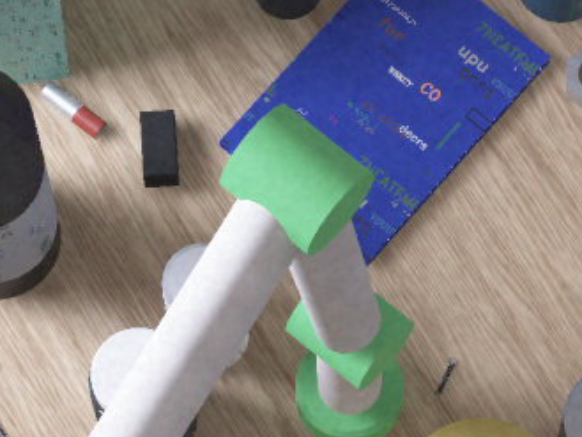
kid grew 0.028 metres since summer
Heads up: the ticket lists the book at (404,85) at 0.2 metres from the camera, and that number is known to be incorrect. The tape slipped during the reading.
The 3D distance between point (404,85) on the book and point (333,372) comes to 0.3 metres.
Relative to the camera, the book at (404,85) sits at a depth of 2.6 metres.
